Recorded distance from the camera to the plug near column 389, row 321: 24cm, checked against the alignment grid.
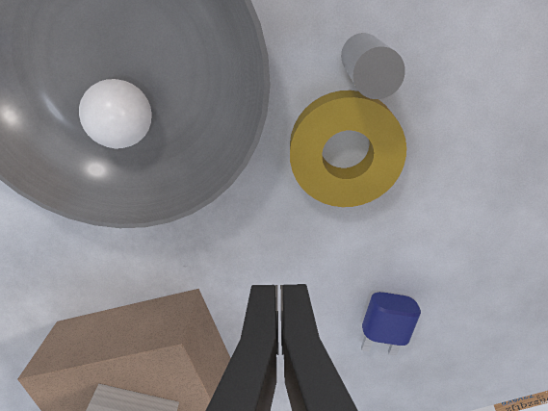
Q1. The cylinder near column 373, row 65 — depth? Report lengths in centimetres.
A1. 15.6cm

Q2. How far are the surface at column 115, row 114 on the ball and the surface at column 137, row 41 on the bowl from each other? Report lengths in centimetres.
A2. 3.7cm

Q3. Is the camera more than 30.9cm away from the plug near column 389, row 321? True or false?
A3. false

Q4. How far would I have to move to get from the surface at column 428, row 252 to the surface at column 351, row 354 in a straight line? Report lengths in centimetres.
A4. 8.2cm

